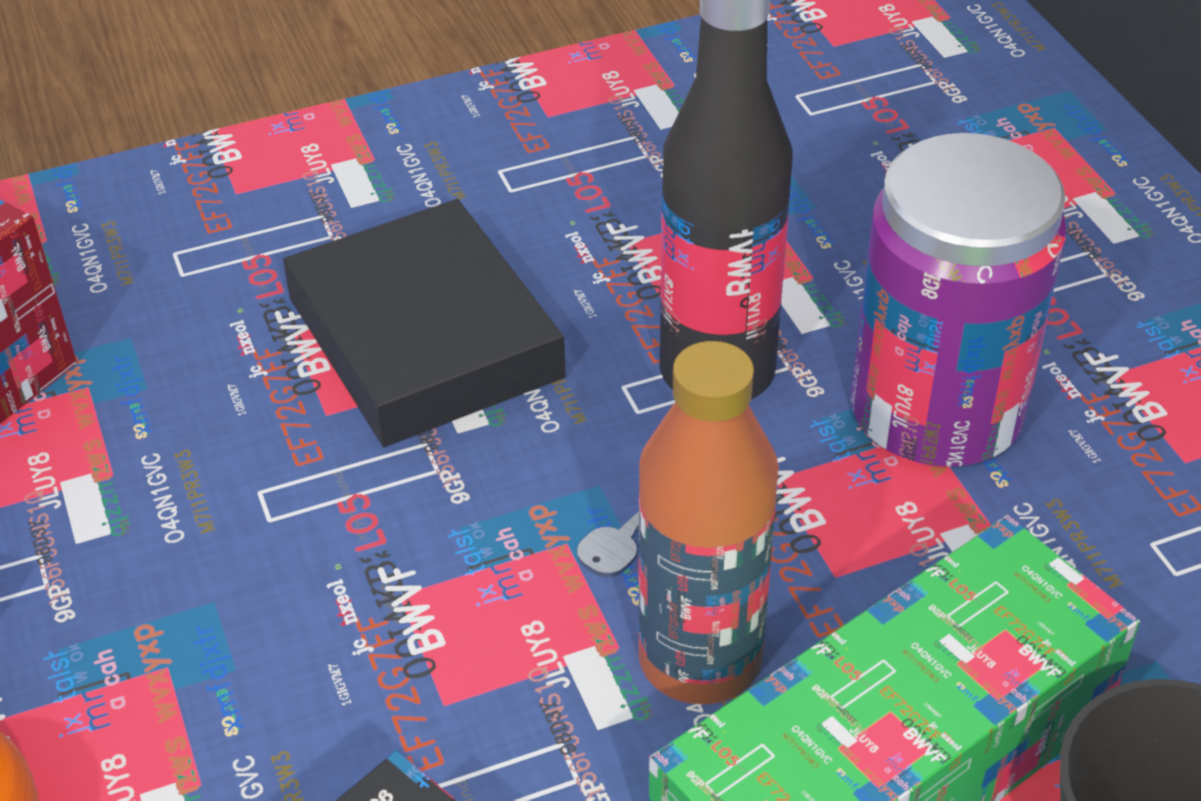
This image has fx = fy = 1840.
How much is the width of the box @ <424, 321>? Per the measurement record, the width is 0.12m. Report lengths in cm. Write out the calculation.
Actual size ≈ 12.0 cm, as given
Answer: 12.0 cm
